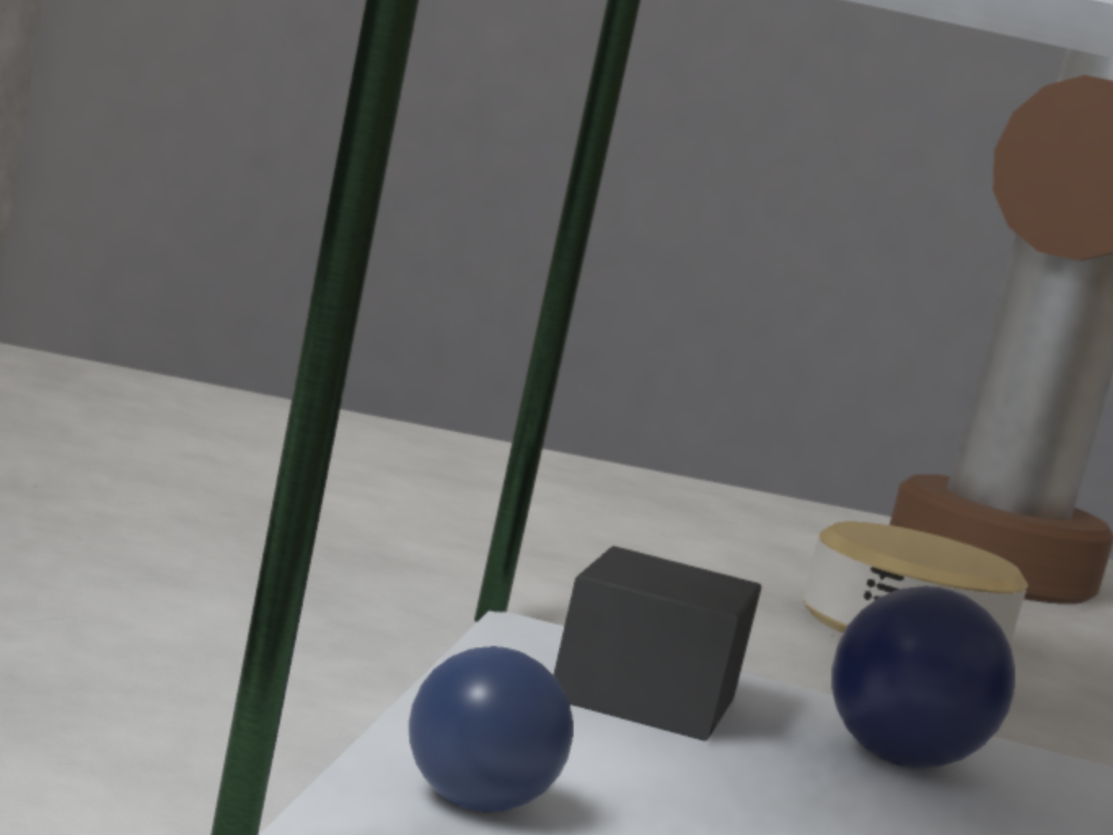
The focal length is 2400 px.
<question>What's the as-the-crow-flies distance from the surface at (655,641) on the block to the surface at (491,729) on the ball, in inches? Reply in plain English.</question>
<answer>5.5 in or so.</answer>
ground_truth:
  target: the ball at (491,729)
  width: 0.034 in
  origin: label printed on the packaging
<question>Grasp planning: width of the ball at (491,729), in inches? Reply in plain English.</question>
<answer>I think there's been a mix-up: it looks like 1.7 in, not 0.034 in.</answer>
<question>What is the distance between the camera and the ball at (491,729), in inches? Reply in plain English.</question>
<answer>It's 23.6 in away.</answer>
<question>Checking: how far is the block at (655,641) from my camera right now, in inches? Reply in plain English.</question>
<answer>Its depth is about 28.7 in.</answer>
